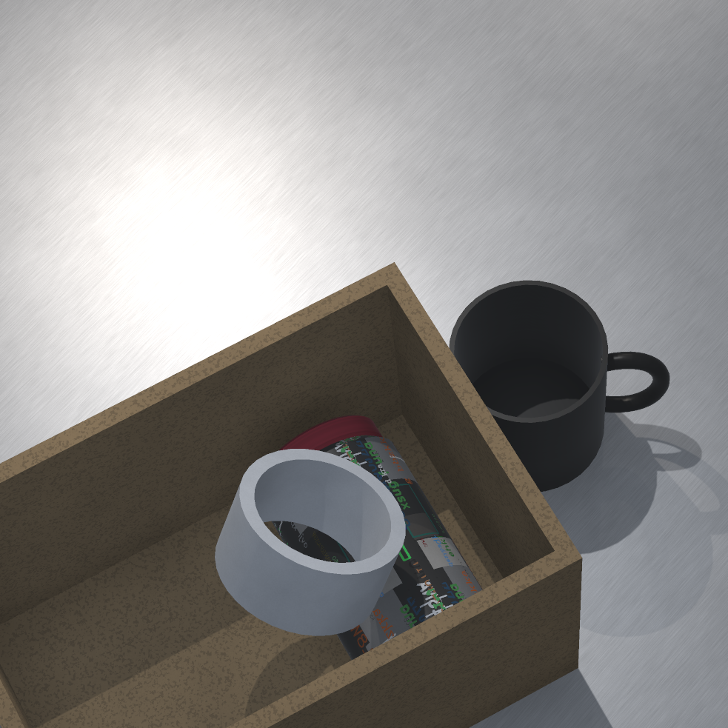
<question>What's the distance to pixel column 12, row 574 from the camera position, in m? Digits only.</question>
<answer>1.43</answer>
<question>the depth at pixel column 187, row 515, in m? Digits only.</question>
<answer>1.48</answer>
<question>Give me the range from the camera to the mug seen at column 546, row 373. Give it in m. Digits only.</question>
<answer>1.53</answer>
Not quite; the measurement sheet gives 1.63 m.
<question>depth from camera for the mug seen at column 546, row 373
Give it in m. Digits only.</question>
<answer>1.63</answer>
